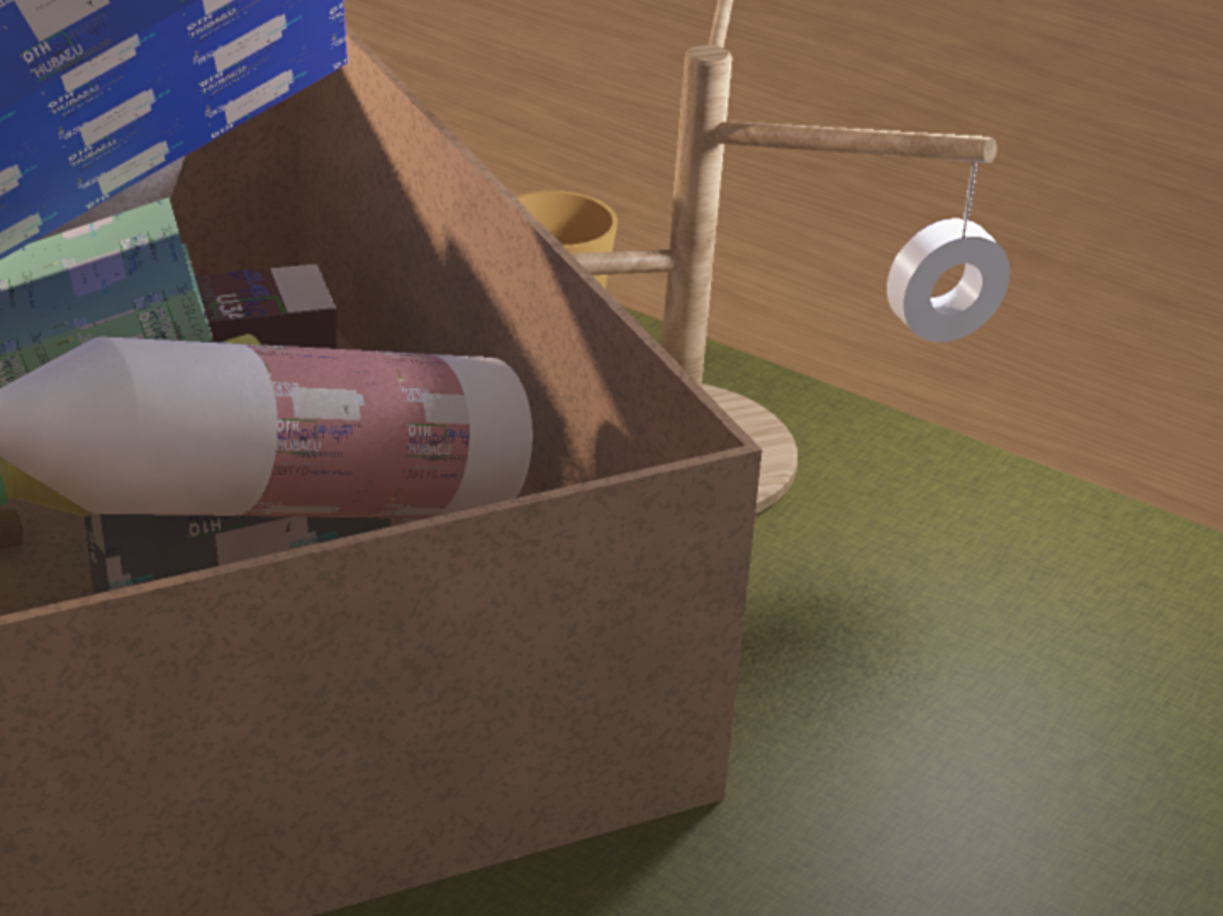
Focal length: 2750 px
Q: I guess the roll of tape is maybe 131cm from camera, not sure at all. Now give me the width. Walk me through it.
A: Depth ≈ 152.4 cm
Edge pixels: (905, 323), (990, 238)
Span in the image = √((990 - 905)² + (323 - 238)²) = 120 px
Physical span = depth × span in the image / focal length = 152.4 × 120 / 2750 = 6.7 cm
